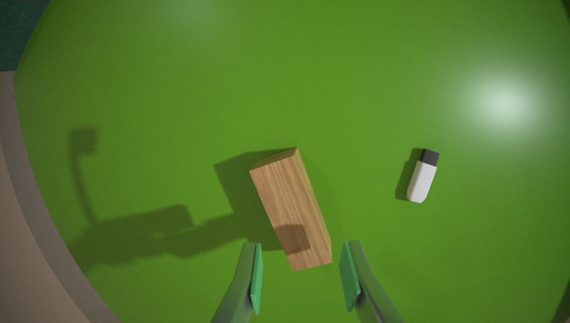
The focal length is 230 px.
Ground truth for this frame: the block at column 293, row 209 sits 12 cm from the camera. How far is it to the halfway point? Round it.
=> It works out to 6 cm.
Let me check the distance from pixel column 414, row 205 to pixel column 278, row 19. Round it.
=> 15 cm
